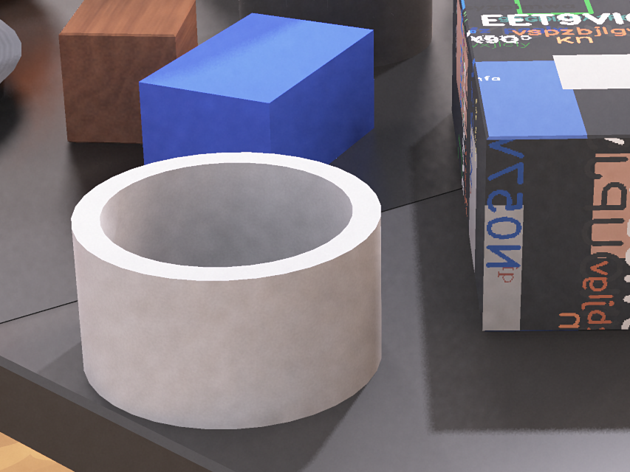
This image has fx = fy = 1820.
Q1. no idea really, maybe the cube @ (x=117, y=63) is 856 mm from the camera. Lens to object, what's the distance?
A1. 708 mm

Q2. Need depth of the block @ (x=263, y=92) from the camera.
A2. 655 mm

